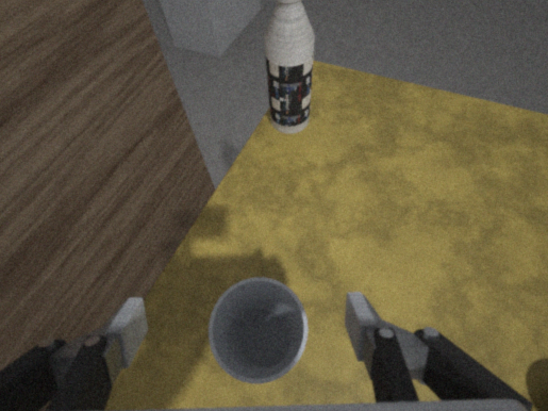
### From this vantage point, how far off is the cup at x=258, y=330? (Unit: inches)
12.7 inches

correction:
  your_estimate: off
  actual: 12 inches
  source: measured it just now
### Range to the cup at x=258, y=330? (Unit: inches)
12 inches

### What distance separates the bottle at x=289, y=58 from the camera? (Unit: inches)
13.2 inches

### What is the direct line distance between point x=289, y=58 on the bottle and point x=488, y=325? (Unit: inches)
13.2 inches

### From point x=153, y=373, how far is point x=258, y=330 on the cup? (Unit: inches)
4.1 inches

